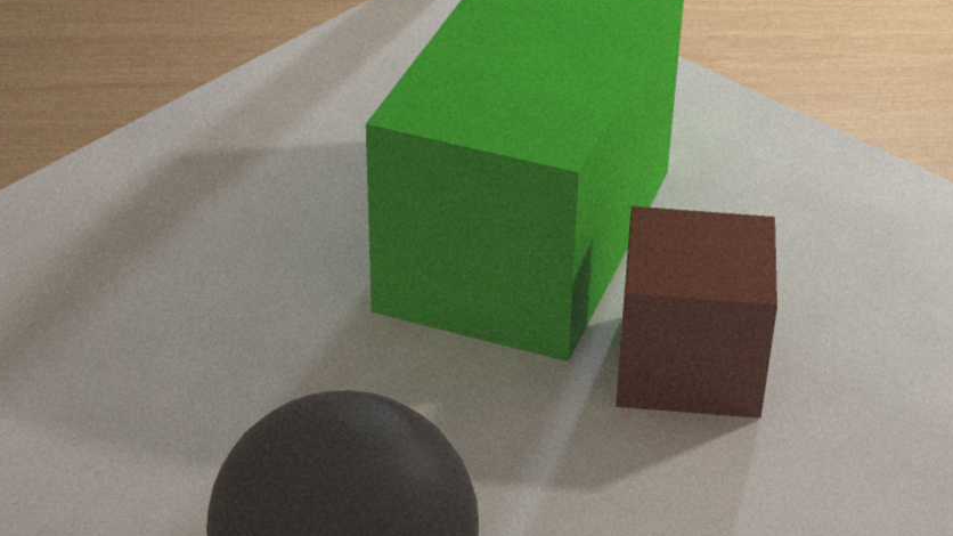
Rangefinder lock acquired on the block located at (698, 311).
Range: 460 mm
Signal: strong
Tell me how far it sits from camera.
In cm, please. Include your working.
Depth = 46.0 cm (given)
No estimate is needed, so the answer is 46.0 cm.
